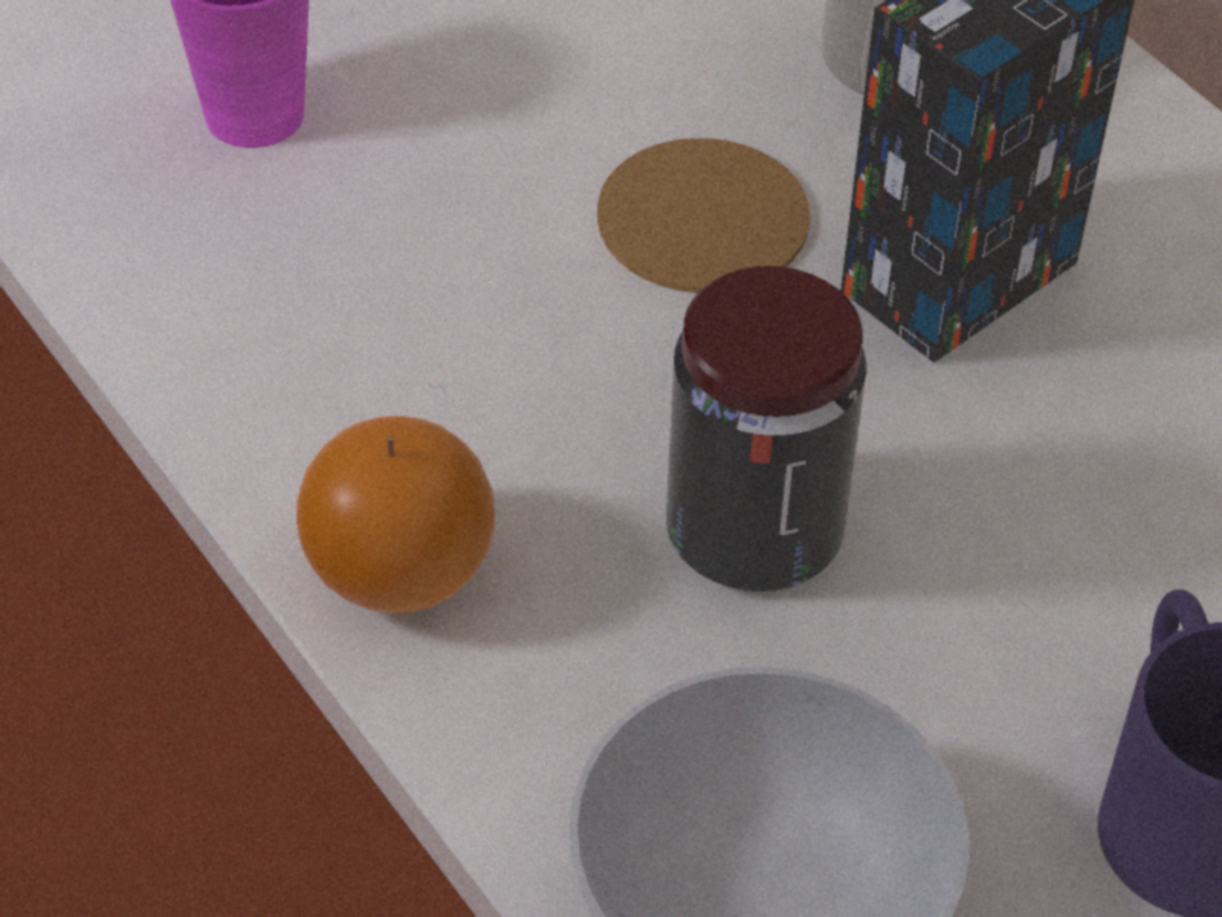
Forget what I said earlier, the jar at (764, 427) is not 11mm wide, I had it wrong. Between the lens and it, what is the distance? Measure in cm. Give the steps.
Actual size ≈ 7.3 cm
Edge pixels: (671, 423), (858, 433)
Size in the image = √((858 − 671)² + (433 − 423)²) = 187 px
Focal length ≈ 2580 px
Depth = focal length × actual size / size in the image = 2580 × 7.3 / 187 = 100.7 cm
